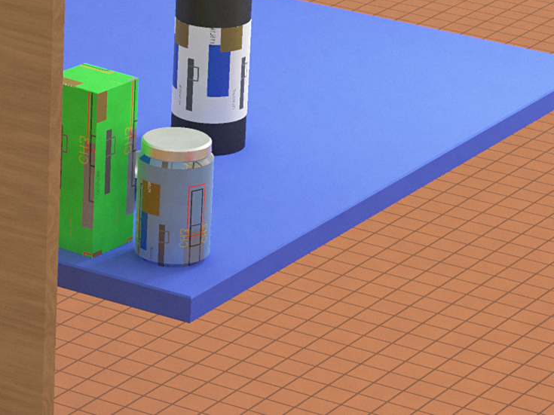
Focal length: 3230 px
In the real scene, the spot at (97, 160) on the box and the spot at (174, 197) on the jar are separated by 0.3 feet, point to point.
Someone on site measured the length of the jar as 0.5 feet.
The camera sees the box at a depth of 11.5 feet.
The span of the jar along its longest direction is 0.5 feet.
